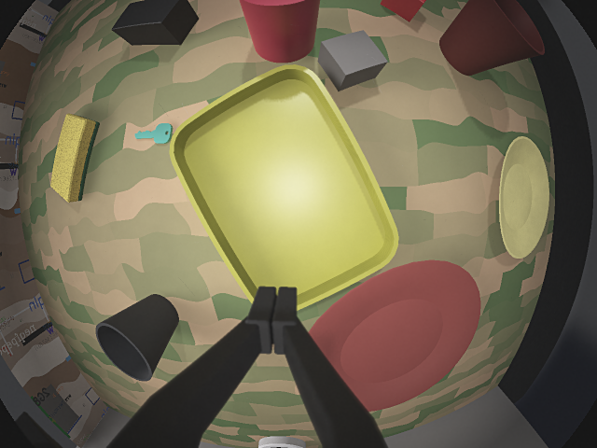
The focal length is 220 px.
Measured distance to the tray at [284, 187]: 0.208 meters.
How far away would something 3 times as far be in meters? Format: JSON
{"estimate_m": 0.624}
